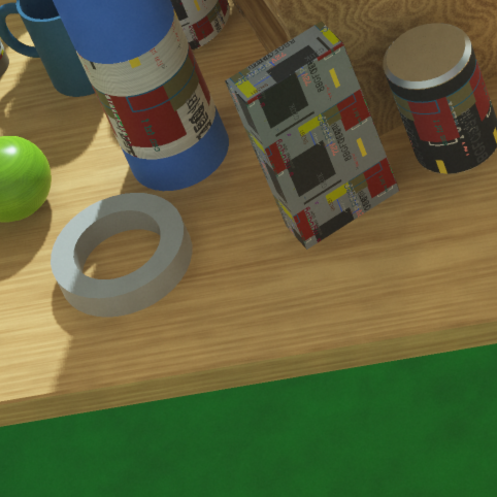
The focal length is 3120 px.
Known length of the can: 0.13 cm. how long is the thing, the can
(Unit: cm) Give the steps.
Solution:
0.13 cm can't be right, so I'll go by the picture.
Distance from the camera ≈ 254.8 cm
Edge pixels: (417, 27), (466, 170)
Size in the image = sqrt((466 - 417)^2 + (170 - 27)^2) = 151 px
Actual size = distance from the camera * size in the image / focal length = 254.8 * 151 / 3120 = 12.3 cm
